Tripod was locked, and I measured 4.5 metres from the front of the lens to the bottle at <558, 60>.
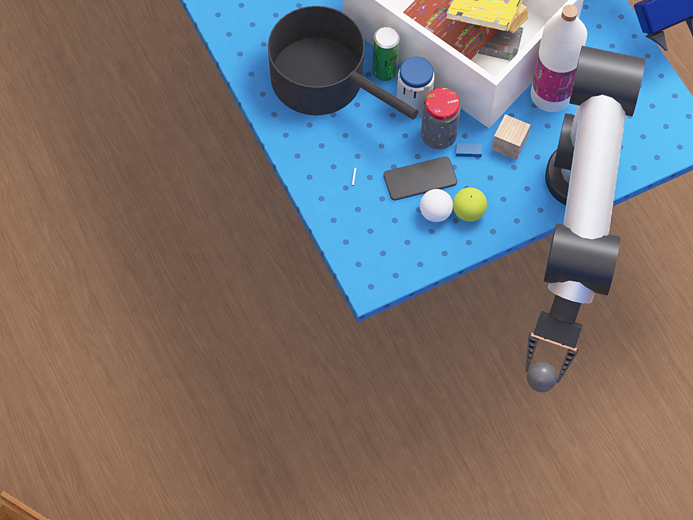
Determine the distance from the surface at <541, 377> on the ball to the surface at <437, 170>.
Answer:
around 0.73 metres
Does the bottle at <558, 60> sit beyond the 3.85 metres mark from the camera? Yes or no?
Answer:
yes
